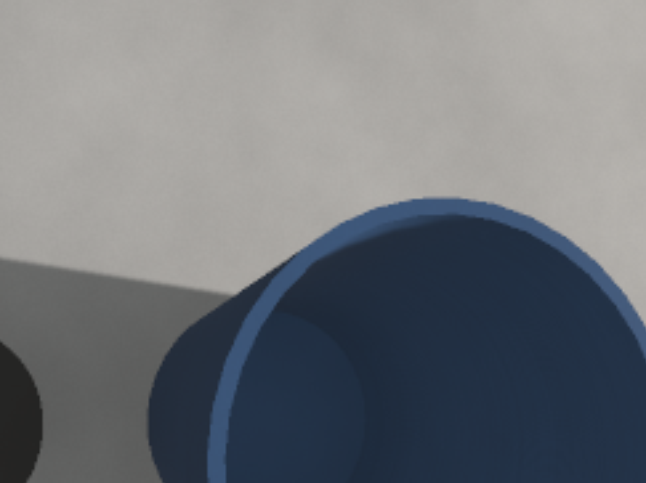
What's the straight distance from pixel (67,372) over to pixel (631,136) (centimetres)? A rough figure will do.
19
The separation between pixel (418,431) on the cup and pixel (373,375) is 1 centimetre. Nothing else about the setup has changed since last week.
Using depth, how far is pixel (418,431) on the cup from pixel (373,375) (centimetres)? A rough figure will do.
1
